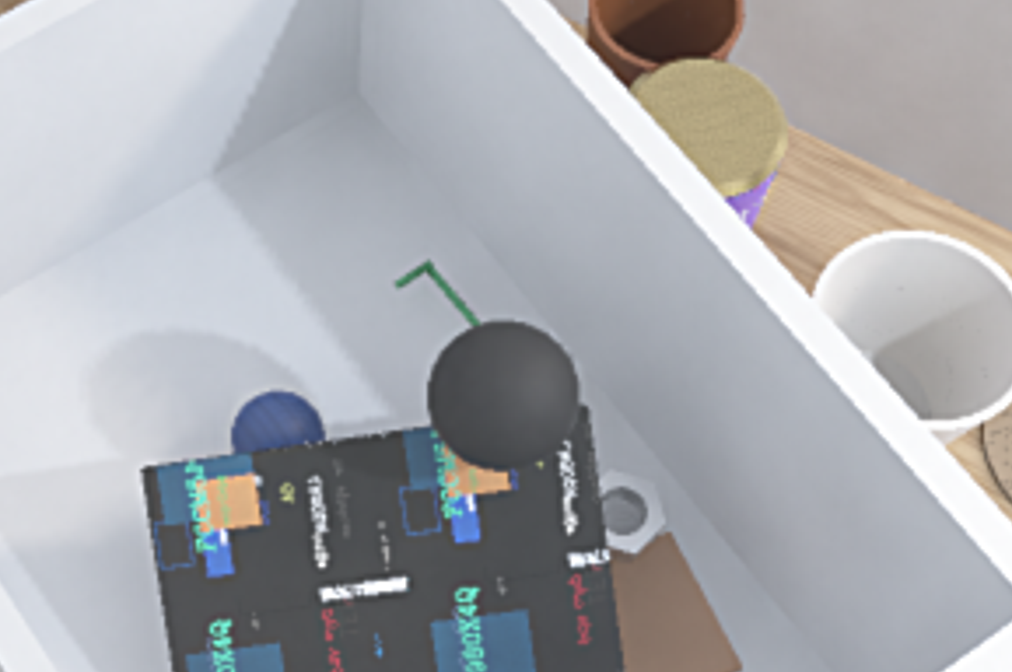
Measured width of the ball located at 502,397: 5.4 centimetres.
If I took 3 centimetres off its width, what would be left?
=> 2.4 centimetres.
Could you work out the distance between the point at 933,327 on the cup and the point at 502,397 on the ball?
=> 23.6 centimetres.
